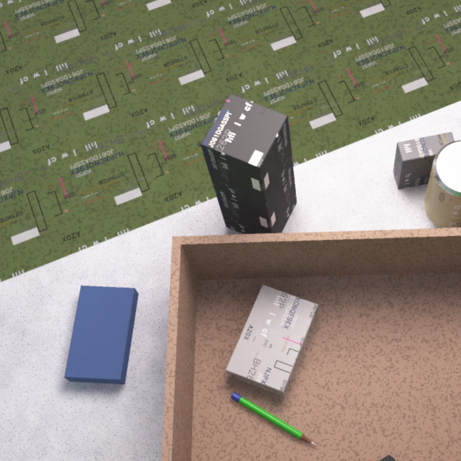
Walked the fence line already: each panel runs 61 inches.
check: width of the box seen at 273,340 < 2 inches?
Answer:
no
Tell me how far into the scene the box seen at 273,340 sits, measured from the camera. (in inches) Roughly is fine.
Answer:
37
